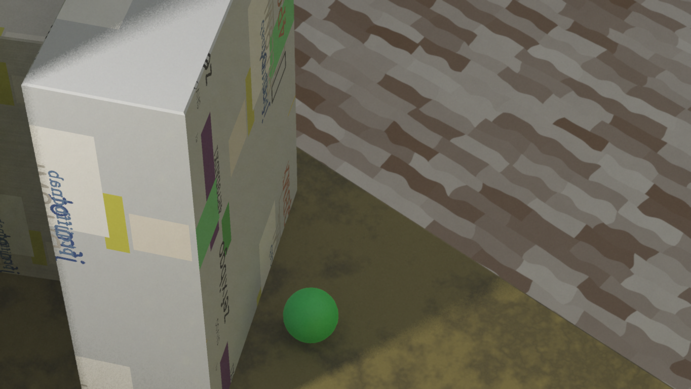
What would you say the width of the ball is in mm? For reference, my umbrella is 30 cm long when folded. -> 27 millimetres
